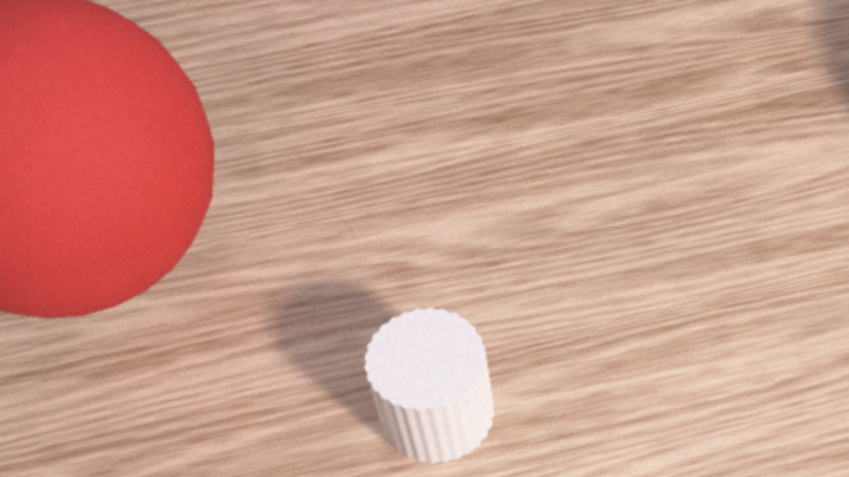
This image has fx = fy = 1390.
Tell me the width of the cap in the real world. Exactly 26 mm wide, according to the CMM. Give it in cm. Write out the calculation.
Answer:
Actual span ≈ 2.6 cm (your figure)
No estimate is needed, so the answer is 2.6 cm.
